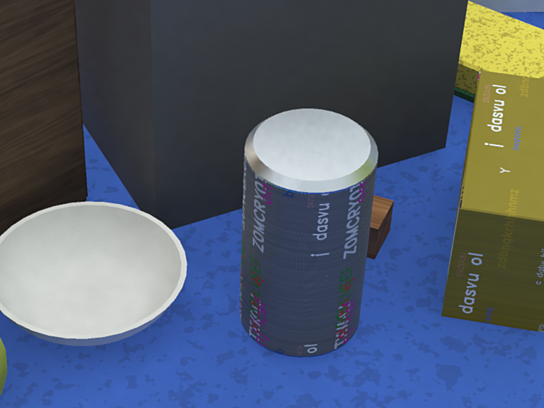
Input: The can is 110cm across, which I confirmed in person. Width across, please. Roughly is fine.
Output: About 6cm, going by the photo. Is 110cm a typo?
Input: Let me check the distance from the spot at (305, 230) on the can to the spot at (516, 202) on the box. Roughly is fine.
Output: around 12cm
